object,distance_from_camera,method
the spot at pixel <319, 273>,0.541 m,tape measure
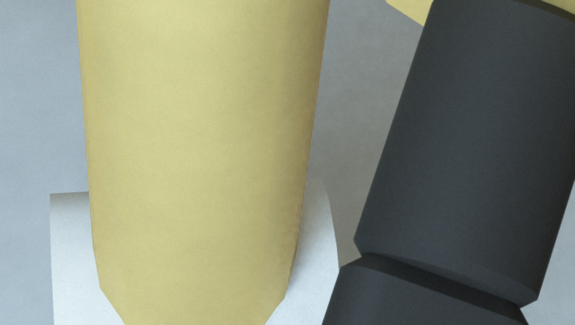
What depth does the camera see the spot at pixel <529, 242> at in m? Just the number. 0.314
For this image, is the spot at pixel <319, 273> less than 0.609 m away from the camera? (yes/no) Yes.
